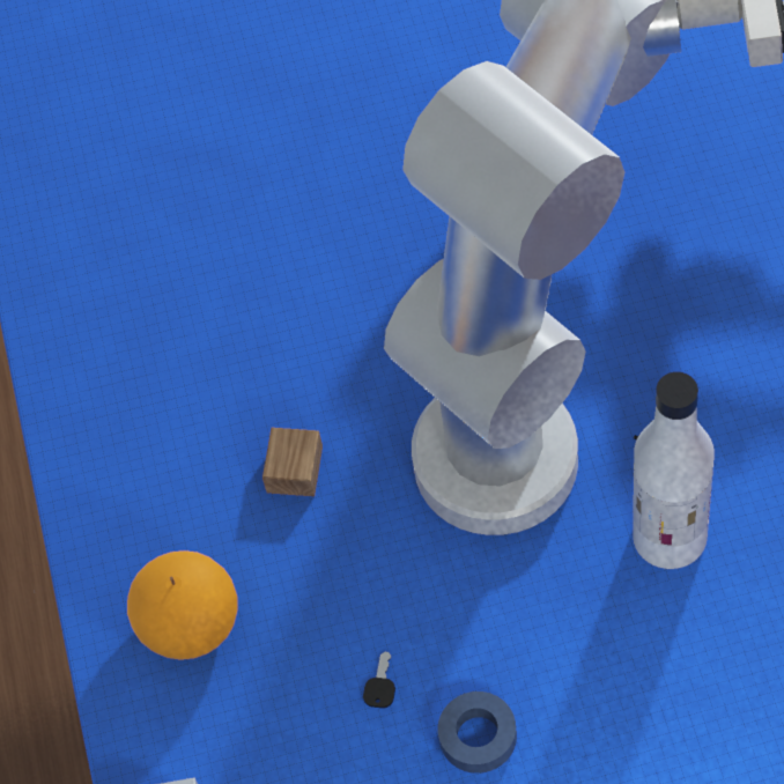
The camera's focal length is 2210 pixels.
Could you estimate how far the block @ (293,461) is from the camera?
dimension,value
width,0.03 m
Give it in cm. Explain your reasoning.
Actual size ≈ 3.0 cm (given)
Edge pixels: (266, 459), (319, 463)
Size in pixels = √((319 - 266)² + (463 - 459)²) = 53 px
Depth = focal length · actual size / size in pixels = 2210 · 3.0 / 53 = 125.1 cm
